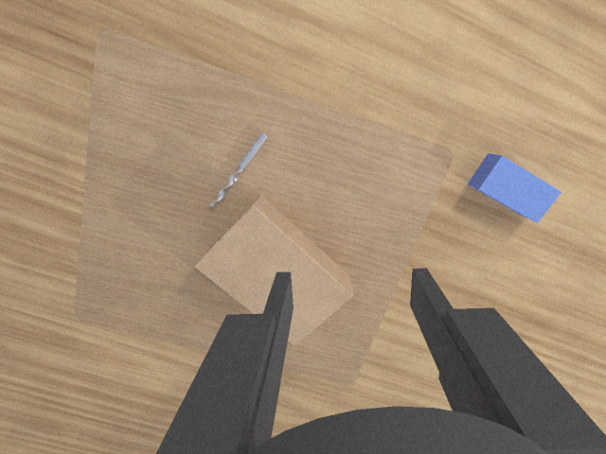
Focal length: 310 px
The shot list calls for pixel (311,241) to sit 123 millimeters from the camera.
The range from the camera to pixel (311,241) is 247 millimeters.
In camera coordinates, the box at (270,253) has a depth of 220 millimeters.
